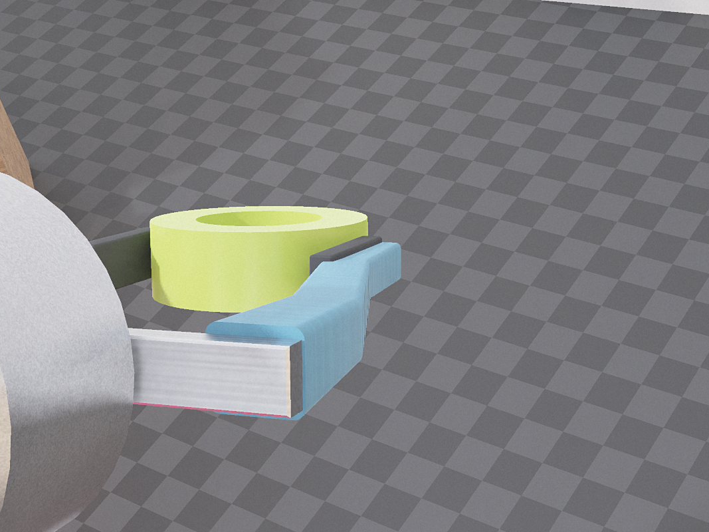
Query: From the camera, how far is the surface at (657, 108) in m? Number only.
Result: 2.015
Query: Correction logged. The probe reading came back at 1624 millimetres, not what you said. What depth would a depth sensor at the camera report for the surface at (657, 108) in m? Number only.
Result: 1.624
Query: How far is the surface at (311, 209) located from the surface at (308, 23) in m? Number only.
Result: 1.668
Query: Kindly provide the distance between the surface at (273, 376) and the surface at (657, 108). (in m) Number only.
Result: 1.512
